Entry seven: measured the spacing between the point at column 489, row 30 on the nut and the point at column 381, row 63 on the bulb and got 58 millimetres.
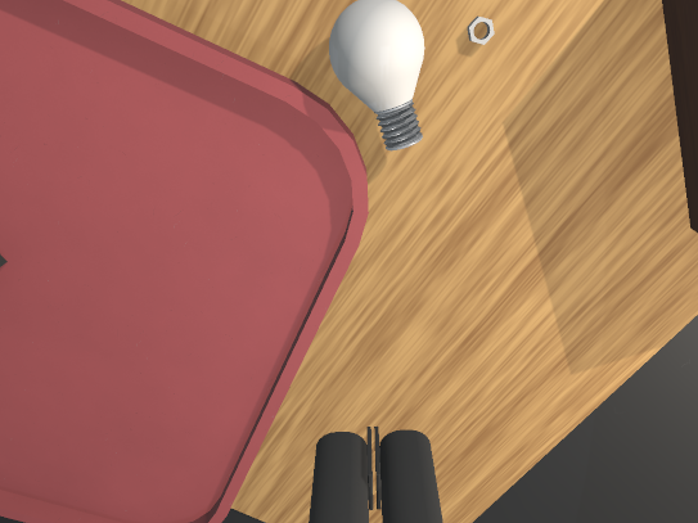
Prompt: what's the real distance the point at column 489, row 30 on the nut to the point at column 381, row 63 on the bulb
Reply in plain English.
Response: The 3D distance between the point at column 489, row 30 on the nut and the point at column 381, row 63 on the bulb comes to 58 millimetres.

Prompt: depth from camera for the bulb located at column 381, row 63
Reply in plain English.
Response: The depth of the bulb located at column 381, row 63 is 194 millimetres.

